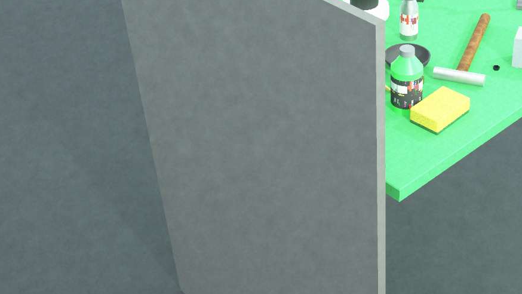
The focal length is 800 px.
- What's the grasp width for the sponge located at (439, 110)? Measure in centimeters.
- 8 cm
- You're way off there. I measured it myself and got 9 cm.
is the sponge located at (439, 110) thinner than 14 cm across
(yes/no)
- yes
